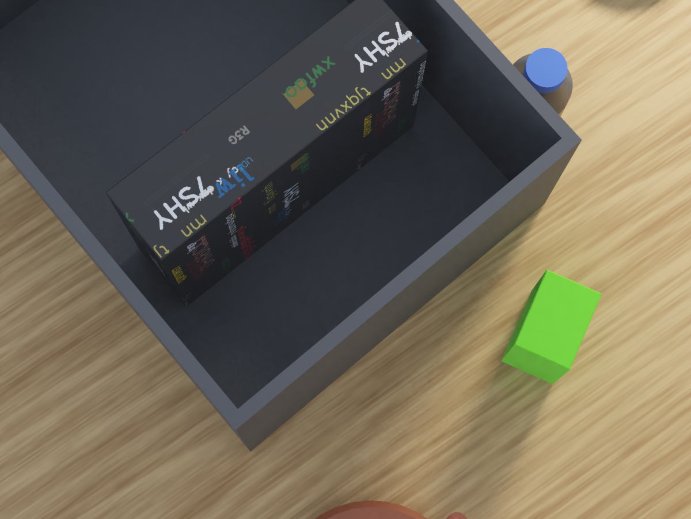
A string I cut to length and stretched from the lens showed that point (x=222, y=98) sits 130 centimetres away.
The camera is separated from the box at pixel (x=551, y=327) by 116.6 centimetres.
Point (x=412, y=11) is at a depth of 118.3 centimetres.
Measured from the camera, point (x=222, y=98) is 130 centimetres away.
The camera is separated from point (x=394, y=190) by 128.3 centimetres.
